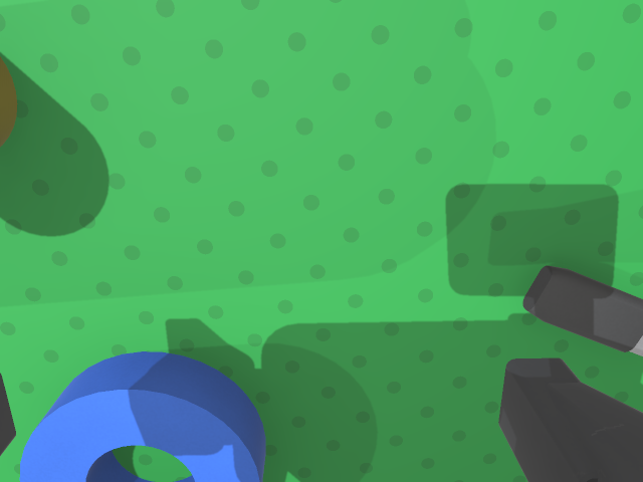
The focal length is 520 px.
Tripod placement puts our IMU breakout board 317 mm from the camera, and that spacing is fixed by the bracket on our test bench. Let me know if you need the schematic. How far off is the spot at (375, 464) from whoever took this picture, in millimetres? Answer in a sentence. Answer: The spot at (375, 464) is at a depth of 173 mm.
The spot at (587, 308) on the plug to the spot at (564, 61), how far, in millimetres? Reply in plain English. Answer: Straight-line distance, the spot at (587, 308) on the plug to the spot at (564, 61): 67 mm.
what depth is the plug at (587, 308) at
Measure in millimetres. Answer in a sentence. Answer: The plug at (587, 308) is at a depth of 146 mm.
